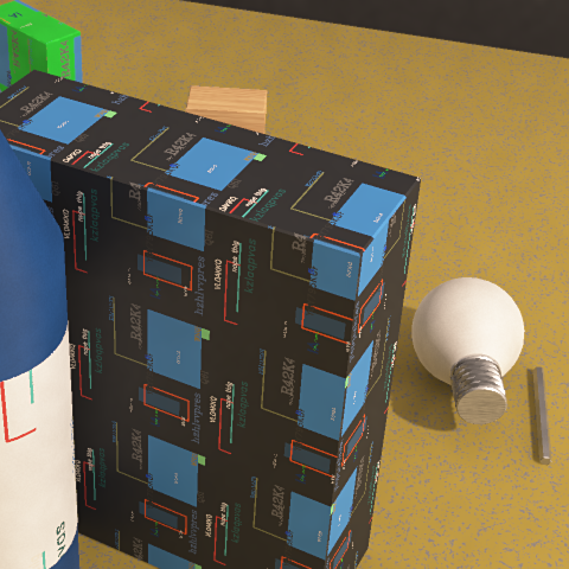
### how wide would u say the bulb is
5.5 centimeters

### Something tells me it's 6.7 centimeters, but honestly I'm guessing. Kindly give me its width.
5.5 centimeters

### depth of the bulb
66.4 centimeters

